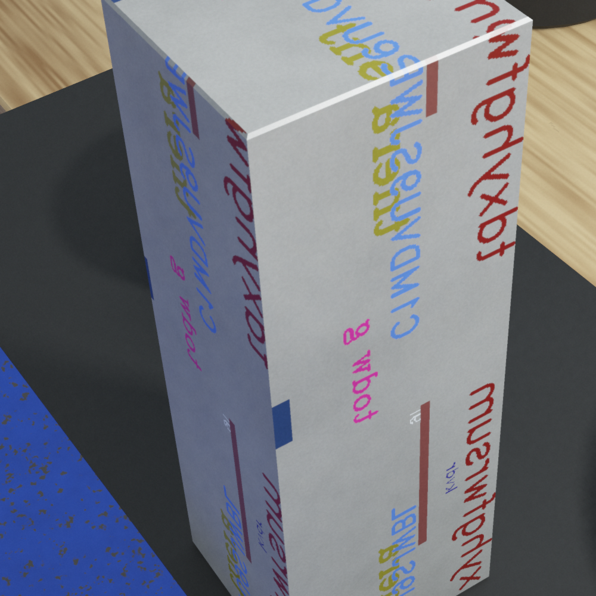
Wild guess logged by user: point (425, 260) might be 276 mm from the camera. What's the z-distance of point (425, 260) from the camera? The camera is 340 mm from point (425, 260).
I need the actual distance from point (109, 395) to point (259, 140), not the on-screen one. 256 mm or so.
